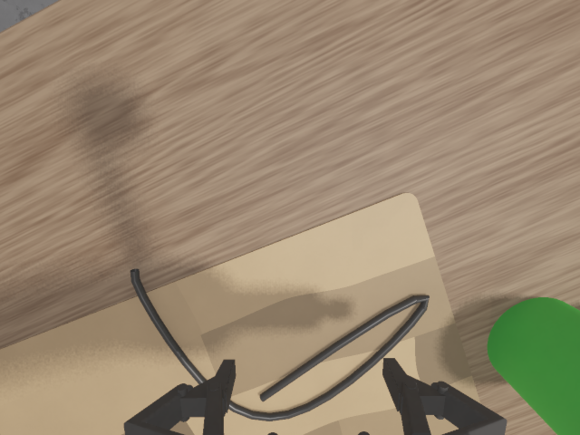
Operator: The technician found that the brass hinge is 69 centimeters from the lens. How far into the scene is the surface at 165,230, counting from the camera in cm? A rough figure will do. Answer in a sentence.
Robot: I'd say 22 centimeters.
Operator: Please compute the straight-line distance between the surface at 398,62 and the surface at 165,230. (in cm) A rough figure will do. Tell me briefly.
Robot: Straight line: 19 centimeters.
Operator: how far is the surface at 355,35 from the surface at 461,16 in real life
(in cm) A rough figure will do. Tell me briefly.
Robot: Roughly 7 centimeters in a straight line.
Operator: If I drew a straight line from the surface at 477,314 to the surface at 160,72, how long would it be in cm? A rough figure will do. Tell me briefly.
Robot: Roughly 28 centimeters.
